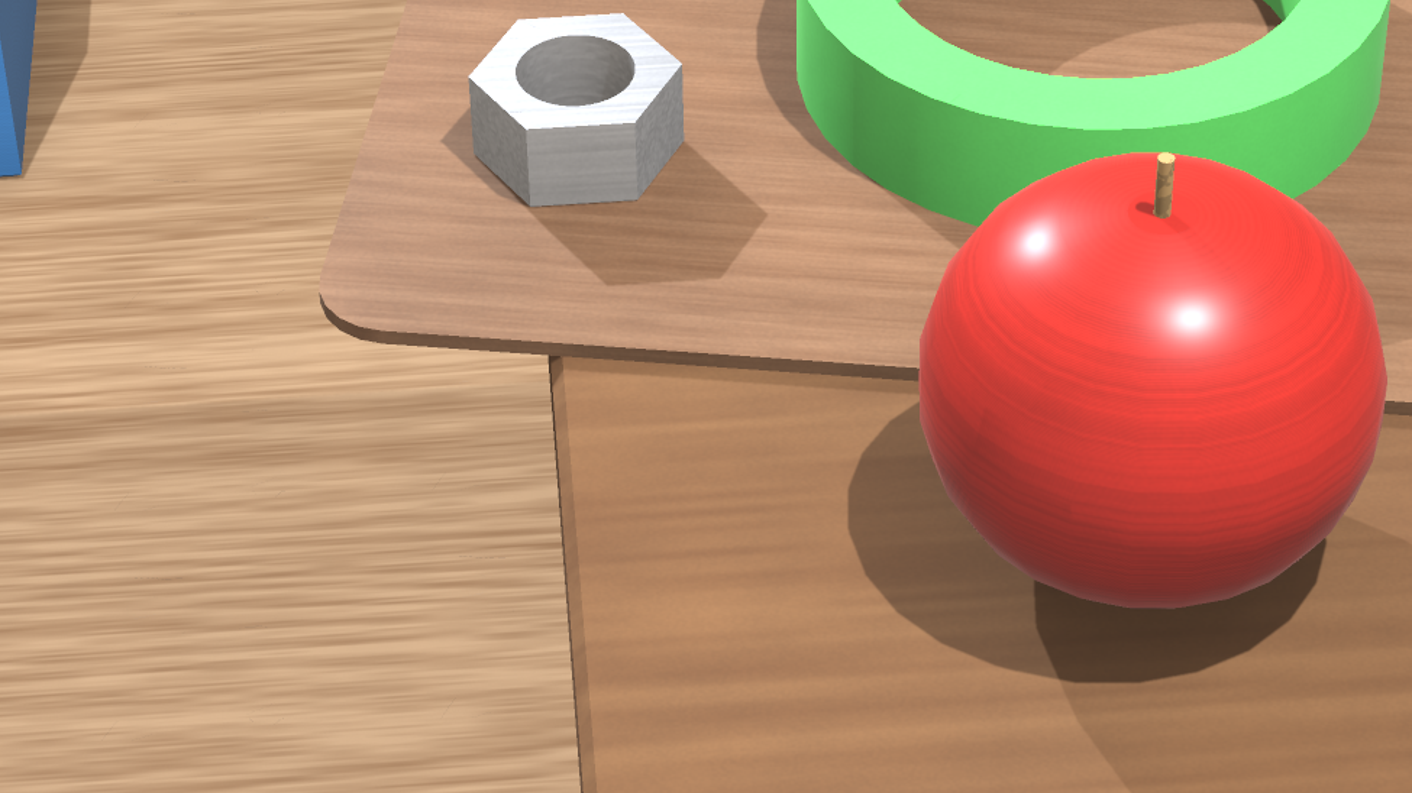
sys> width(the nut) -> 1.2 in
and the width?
1.2 in.
